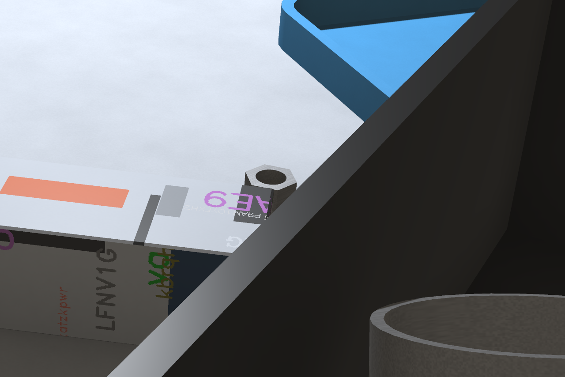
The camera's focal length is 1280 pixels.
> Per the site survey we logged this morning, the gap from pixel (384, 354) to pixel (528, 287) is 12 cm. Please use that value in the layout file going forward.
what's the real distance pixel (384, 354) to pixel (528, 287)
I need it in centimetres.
12
